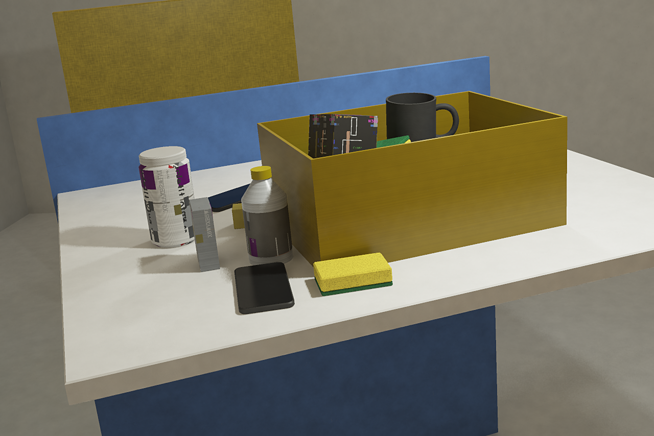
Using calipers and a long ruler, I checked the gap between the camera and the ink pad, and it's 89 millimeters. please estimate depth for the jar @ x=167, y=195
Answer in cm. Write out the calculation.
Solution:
True size ≈ 7.9 cm
Edge pixels: (144, 201), (193, 192)
Apparent size = √((193 - 144)² + (201 - 192)²) = 50 px
Focal length ≈ 800 px
Distance from the camera = focal length · true size / apparent size = 800 · 7.9 / 50 = 126.4 cm
